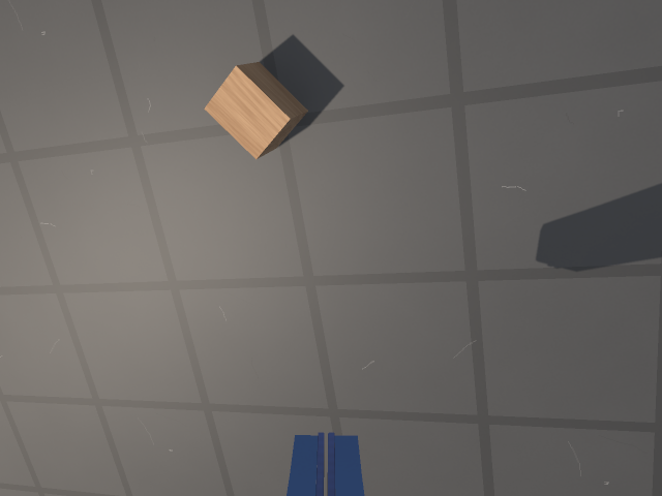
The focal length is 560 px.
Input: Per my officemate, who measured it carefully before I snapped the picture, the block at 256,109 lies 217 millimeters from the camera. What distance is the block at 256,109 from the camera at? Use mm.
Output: 217 mm.
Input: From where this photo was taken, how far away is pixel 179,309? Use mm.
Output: 292 mm.
